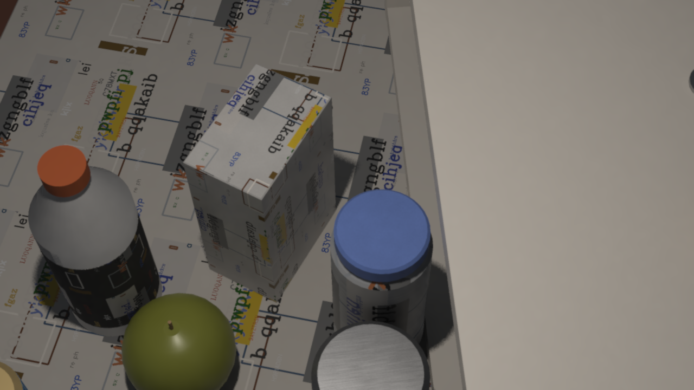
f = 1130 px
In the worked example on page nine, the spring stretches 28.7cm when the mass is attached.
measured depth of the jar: 68.9cm.
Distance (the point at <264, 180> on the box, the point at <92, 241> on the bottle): 11.6cm.
